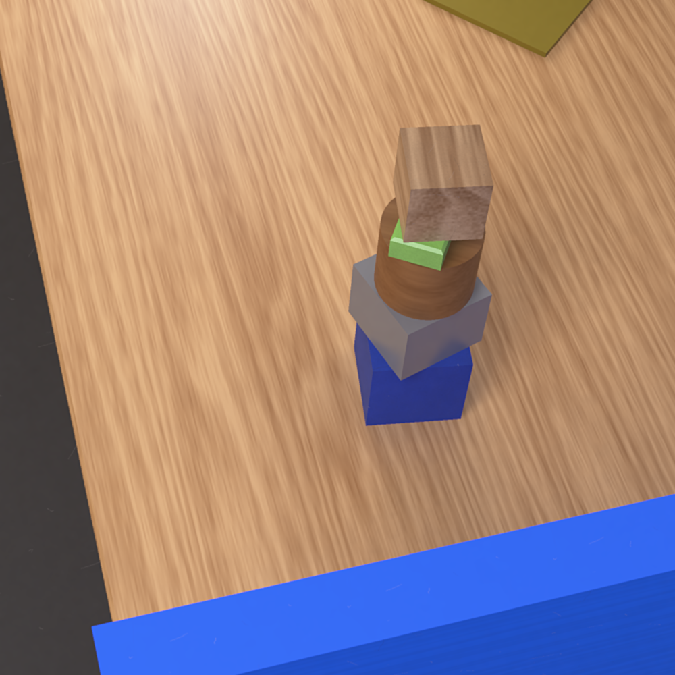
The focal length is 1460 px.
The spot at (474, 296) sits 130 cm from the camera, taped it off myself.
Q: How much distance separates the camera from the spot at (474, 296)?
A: 130 cm
